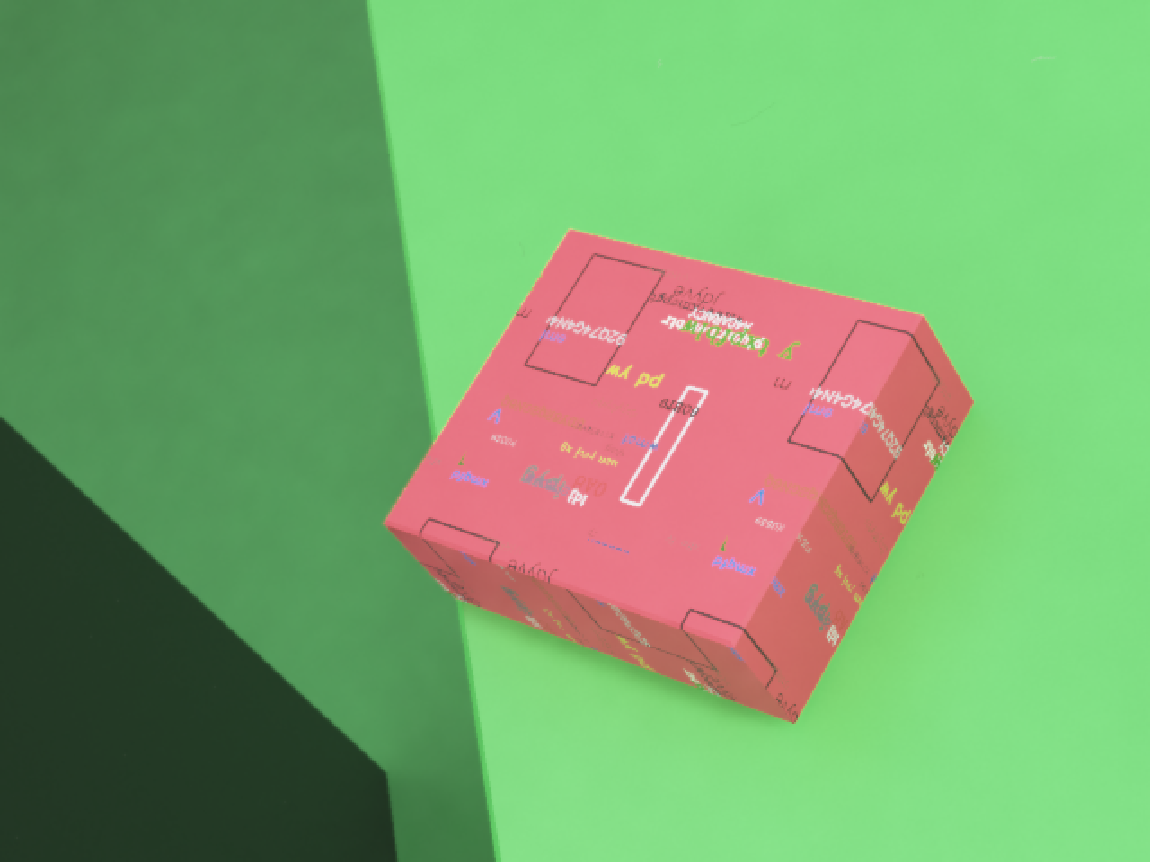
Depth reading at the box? approximately 21 inches
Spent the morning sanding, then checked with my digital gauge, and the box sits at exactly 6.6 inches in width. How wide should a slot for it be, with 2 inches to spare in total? 8.6 inches
